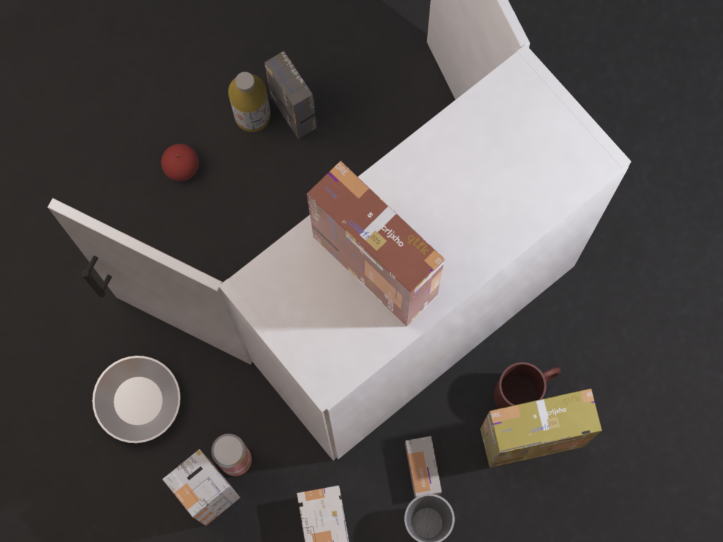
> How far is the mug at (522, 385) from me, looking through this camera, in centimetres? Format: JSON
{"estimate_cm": 254}
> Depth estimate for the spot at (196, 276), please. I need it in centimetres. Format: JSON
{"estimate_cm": 201}
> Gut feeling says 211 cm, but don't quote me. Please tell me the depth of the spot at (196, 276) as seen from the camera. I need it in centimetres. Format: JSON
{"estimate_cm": 201}
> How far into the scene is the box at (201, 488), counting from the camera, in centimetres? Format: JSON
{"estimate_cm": 232}
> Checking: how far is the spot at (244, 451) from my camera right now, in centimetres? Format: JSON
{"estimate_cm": 239}
